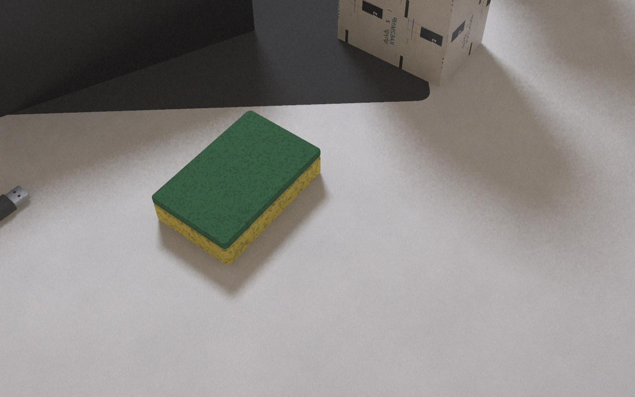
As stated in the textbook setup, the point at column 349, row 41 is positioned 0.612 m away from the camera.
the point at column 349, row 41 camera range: 0.612 m
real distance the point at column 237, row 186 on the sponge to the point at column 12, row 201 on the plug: 0.159 m
